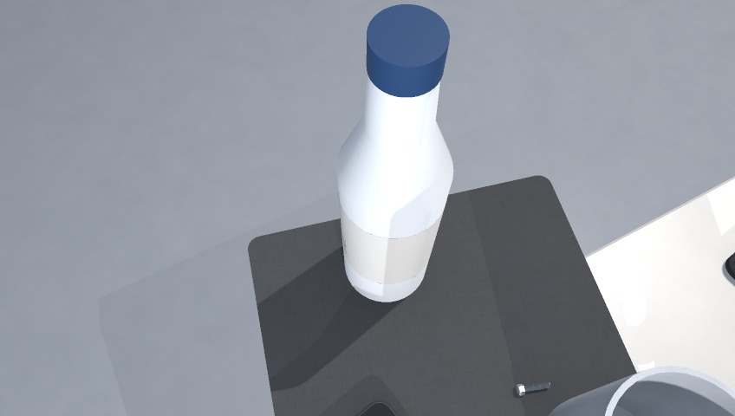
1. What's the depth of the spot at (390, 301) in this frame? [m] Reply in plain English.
The distance from the camera to the spot at (390, 301) is 0.389 m.
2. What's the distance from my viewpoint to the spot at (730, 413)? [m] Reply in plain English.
The range from the camera to the spot at (730, 413) is 0.27 m.
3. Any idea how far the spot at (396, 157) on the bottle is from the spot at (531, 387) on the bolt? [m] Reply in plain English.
Measured point to point, the spot at (396, 157) on the bottle and the spot at (531, 387) on the bolt are 0.208 m apart.
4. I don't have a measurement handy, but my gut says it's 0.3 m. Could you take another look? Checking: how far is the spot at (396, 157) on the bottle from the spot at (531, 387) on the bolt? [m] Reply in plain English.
Straight-line distance, the spot at (396, 157) on the bottle to the spot at (531, 387) on the bolt: 0.208 m.
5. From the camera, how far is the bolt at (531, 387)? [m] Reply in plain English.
The distance from the camera to the bolt at (531, 387) is 0.36 m.
